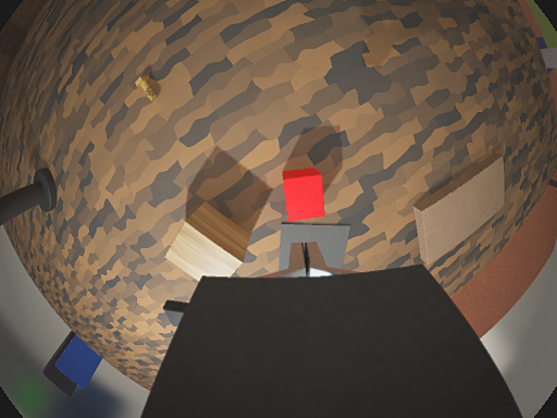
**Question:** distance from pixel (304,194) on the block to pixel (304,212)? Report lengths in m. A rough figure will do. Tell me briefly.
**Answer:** Around 0.02 m, point to point.

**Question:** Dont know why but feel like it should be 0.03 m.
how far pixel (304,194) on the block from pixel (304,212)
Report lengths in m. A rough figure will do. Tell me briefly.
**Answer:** Around 0.02 m.

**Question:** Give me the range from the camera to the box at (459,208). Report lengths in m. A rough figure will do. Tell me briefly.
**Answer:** About 0.21 m.

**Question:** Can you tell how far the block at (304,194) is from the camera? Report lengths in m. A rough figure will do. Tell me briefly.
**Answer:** That's 0.19 m.

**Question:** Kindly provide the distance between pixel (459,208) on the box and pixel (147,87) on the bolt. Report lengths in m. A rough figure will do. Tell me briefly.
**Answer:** Looks like 0.44 m.

